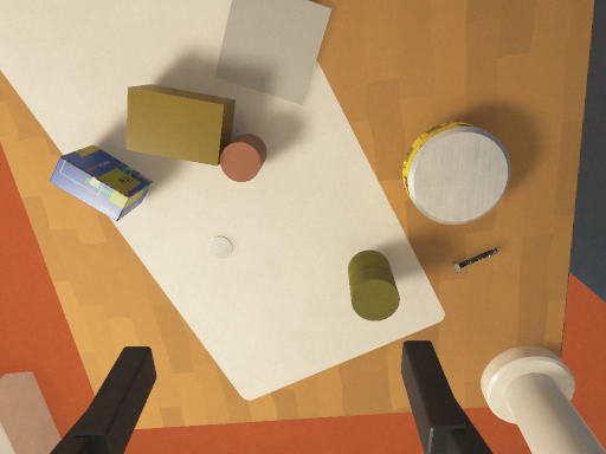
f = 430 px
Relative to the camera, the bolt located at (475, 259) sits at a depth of 41.6 cm.
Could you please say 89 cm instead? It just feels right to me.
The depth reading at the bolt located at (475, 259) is 41.6 cm.
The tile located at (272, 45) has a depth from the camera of 36.1 cm.
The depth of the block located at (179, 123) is 34.4 cm.
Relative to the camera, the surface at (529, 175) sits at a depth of 39.3 cm.
